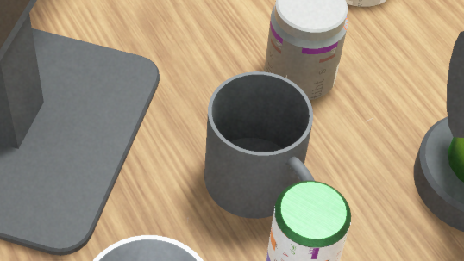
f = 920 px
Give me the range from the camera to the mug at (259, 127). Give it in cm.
81.7 centimeters
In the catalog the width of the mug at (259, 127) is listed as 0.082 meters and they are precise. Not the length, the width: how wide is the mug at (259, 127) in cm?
8.2 centimeters
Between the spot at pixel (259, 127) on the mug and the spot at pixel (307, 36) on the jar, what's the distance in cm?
9.4 centimeters
